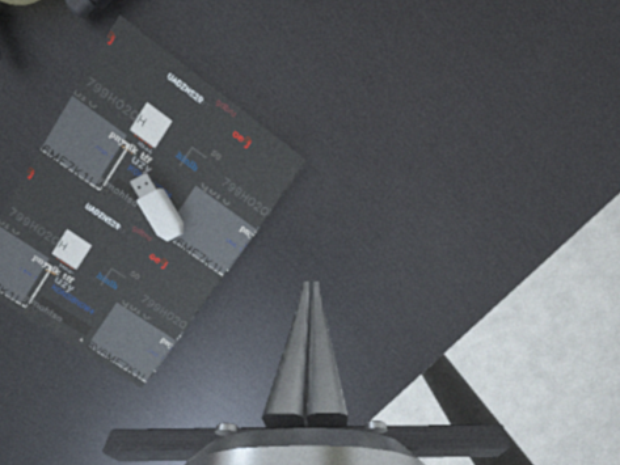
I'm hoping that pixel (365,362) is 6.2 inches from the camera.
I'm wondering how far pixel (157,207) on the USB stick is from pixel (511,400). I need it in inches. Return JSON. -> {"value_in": 57.5}
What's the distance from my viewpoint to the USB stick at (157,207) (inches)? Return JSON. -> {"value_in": 8.3}
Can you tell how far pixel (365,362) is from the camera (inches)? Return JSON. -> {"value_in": 9.6}
